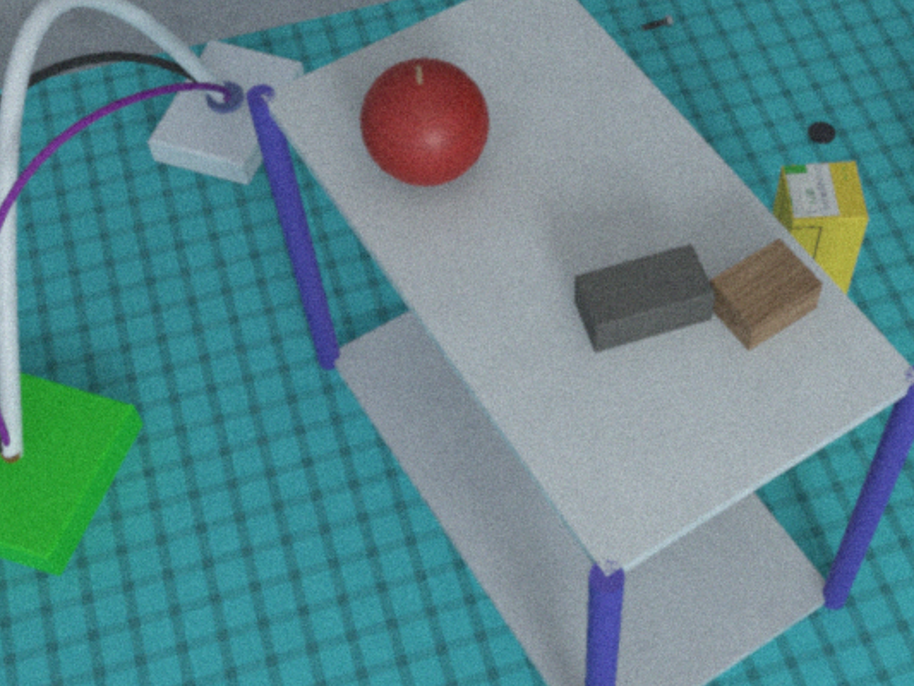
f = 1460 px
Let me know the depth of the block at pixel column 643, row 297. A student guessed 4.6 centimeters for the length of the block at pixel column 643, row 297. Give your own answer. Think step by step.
Real size: about 6.2 cm
Endpoints: (580, 315), (707, 279)
Size in pixels = sqrt((707 - 580)^2 + (315 - 279)^2) = 132 px
Depth = focal length * real size / size in pixels = 1460 * 6.2 / 132 = 68.6 cm
